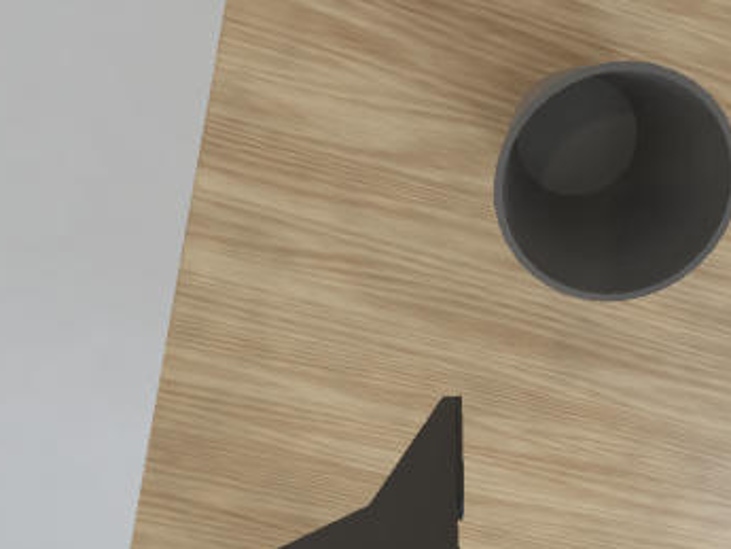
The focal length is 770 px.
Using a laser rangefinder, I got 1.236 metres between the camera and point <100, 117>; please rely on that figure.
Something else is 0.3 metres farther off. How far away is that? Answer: 1.536 metres
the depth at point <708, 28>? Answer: 0.315 metres
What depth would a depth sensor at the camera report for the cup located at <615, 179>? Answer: 0.339 metres
